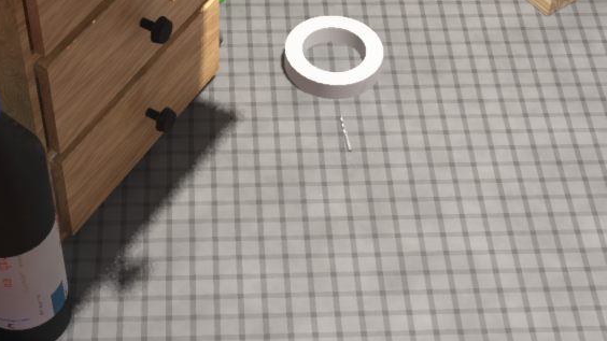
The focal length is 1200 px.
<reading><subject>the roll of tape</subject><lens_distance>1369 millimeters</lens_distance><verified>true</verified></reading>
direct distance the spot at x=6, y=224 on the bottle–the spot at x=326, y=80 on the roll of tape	488 millimeters
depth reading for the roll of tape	1369 millimeters
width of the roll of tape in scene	114 millimeters
